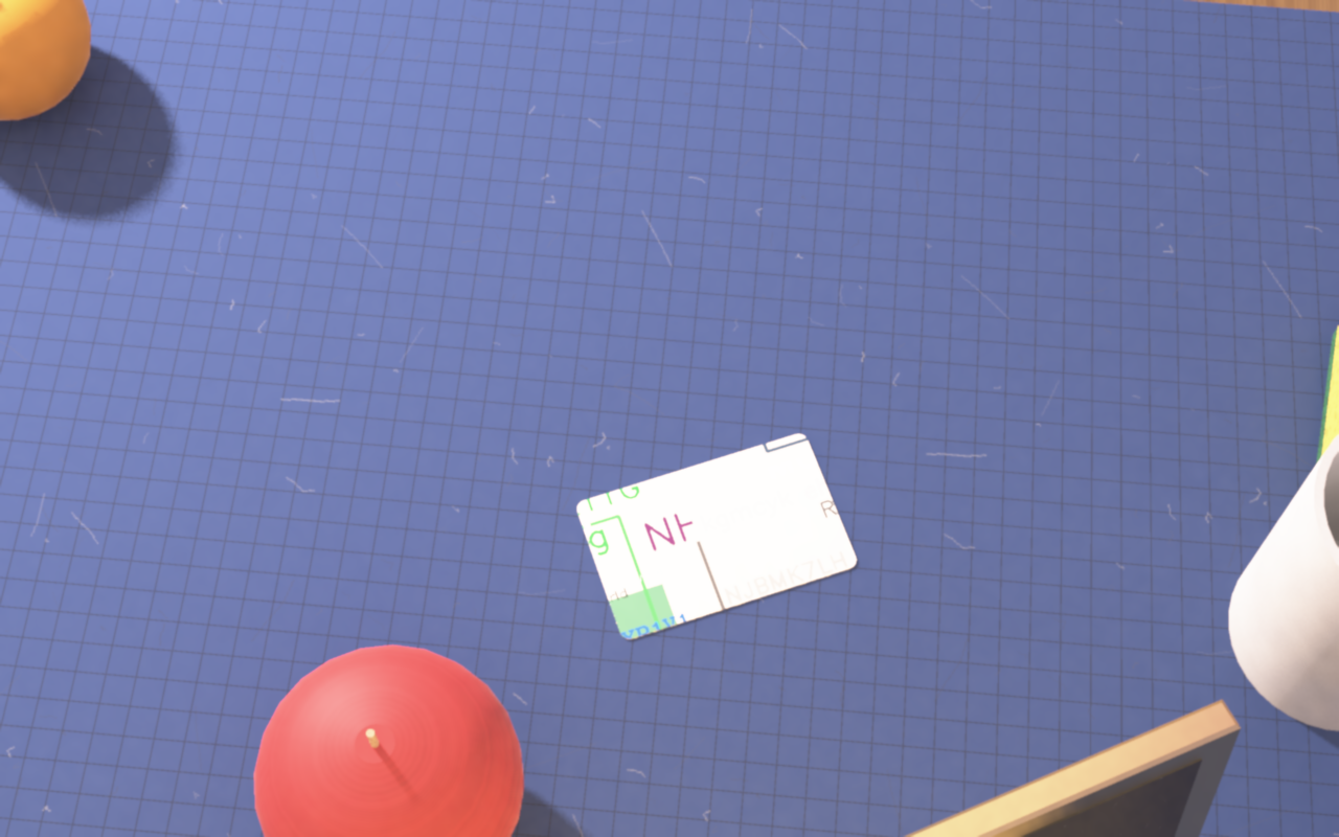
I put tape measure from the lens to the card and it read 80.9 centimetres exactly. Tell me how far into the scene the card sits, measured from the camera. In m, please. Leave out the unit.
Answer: 0.809
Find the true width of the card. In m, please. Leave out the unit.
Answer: 0.06
